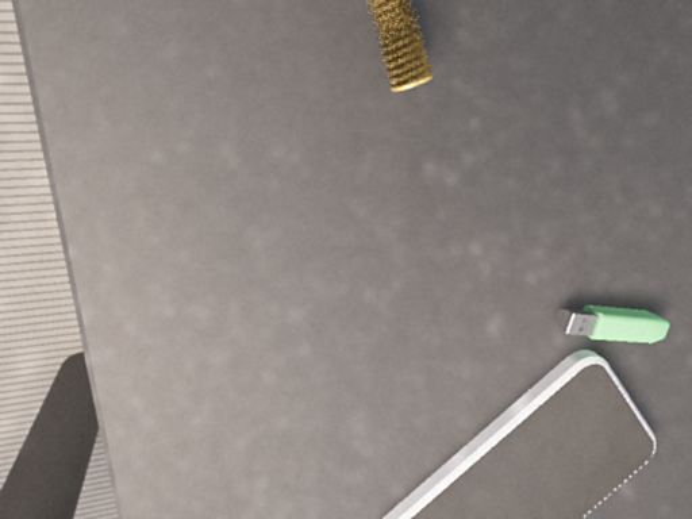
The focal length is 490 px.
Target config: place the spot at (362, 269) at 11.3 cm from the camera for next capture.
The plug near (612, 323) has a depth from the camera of 18.1 cm.
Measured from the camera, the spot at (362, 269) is 15.7 cm away.
